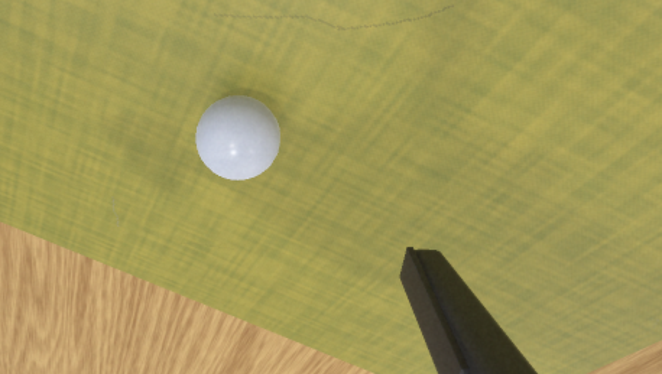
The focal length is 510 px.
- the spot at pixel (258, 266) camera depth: 24.3 centimeters
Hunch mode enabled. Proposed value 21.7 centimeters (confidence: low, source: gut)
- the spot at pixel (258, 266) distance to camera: 24.3 centimeters
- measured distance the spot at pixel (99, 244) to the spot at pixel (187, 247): 4.7 centimeters
